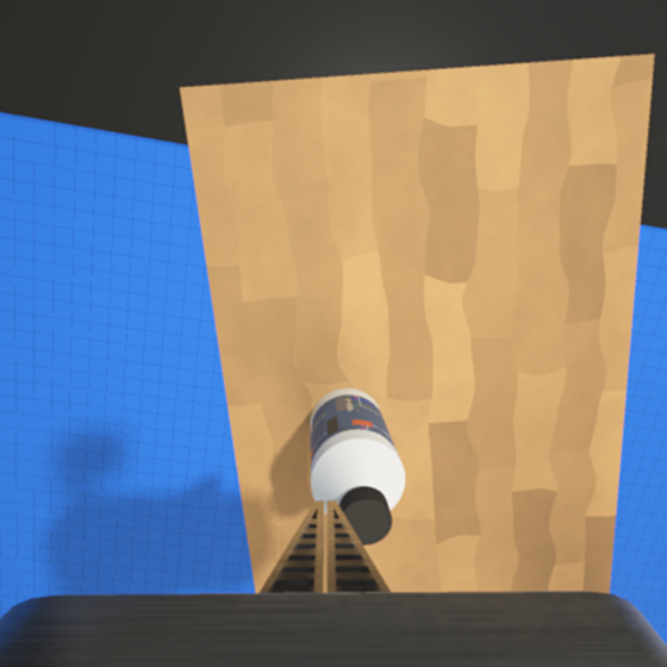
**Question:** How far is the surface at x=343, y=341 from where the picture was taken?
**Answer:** 13.8 inches

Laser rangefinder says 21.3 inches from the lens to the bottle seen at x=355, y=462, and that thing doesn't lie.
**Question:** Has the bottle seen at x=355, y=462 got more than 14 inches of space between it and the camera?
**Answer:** Yes

